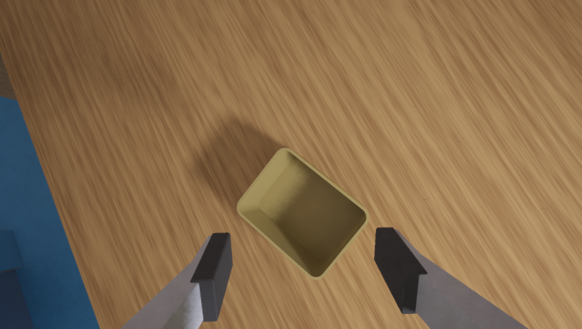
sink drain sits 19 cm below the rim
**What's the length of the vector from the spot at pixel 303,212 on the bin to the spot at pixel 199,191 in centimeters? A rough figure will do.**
13

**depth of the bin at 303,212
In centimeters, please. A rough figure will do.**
32

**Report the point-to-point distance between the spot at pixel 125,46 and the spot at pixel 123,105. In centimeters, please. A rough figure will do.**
8

